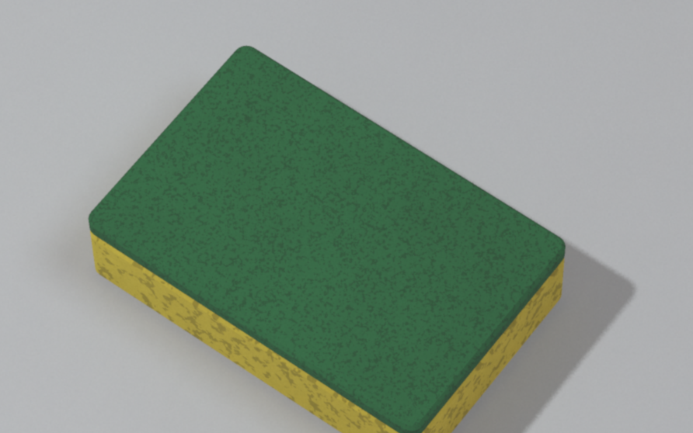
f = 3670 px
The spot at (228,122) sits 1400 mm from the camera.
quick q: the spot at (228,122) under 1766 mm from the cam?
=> yes
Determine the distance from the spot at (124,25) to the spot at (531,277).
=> 215 mm
